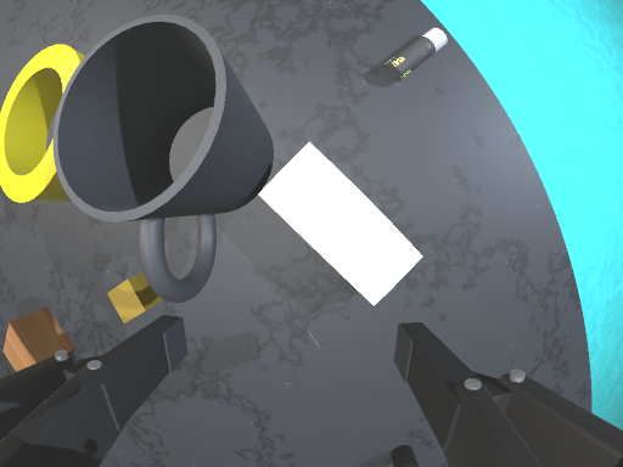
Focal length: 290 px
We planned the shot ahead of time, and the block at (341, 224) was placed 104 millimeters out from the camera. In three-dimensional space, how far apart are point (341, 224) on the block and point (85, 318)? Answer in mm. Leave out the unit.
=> 158
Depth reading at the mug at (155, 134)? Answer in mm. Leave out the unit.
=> 104
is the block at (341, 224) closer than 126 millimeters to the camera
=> yes
